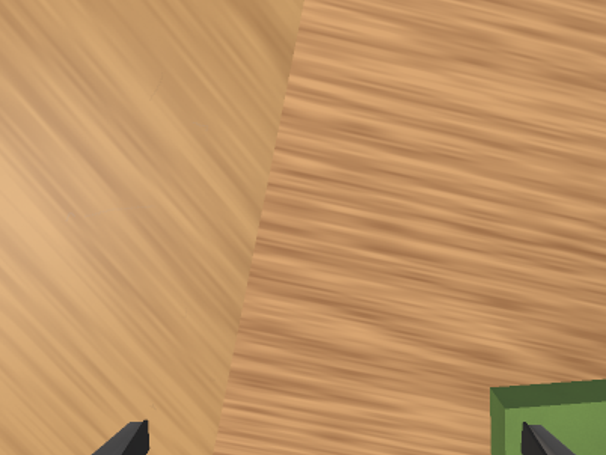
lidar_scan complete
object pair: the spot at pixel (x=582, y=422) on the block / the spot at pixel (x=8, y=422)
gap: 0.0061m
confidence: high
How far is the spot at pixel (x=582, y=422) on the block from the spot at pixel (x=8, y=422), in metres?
It looks closer to 0.232m, so I'd double-check that 0.0061m.

